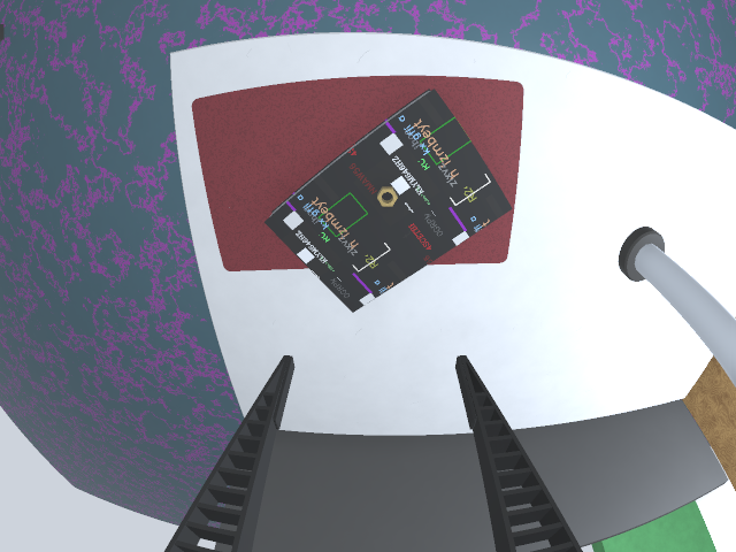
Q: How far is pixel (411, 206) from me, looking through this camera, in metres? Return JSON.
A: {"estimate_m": 0.384}
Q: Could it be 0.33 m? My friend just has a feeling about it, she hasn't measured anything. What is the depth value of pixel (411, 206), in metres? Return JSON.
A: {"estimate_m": 0.384}
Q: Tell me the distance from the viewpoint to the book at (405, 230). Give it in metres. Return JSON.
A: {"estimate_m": 0.399}
